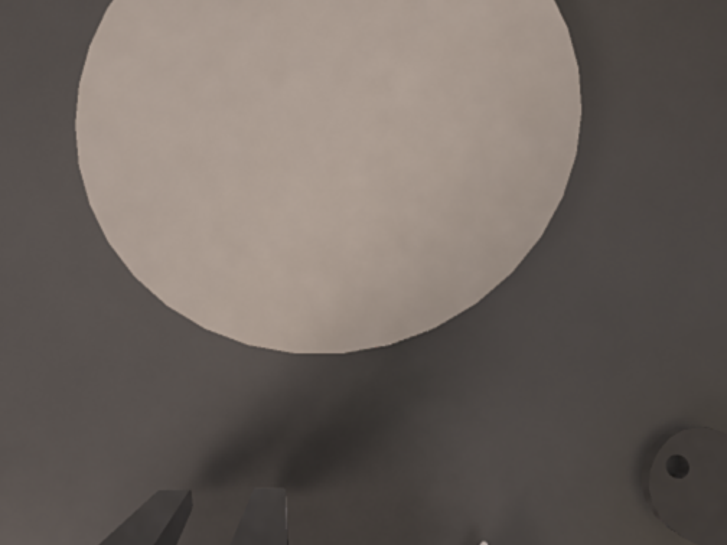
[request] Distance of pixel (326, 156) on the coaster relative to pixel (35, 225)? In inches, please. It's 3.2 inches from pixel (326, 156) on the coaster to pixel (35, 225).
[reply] 3.2 inches
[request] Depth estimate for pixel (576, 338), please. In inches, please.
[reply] 4.8 inches
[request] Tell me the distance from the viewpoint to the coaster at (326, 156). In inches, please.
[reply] 5.1 inches
